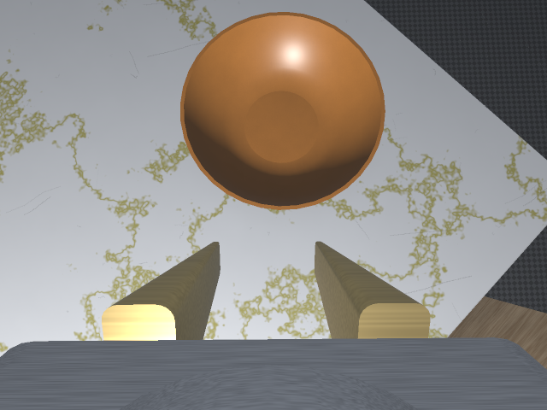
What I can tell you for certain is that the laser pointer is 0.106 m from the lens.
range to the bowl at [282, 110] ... 0.317 m
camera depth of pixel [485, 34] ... 1.006 m
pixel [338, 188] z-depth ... 0.265 m
